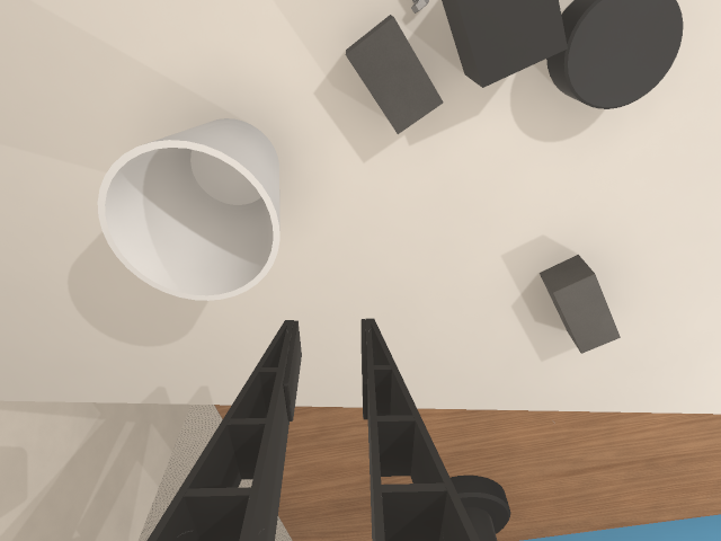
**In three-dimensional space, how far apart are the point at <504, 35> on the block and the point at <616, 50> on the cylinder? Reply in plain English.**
2.4 in

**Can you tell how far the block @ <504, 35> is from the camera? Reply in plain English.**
7.9 in from the camera.

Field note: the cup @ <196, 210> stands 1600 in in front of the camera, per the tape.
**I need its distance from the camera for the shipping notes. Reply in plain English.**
1600 in can't be right. It looks like about 10.2 in.

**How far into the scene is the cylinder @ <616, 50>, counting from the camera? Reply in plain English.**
8.5 in from the camera.

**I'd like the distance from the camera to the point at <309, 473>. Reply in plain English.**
It's 17.1 in away.

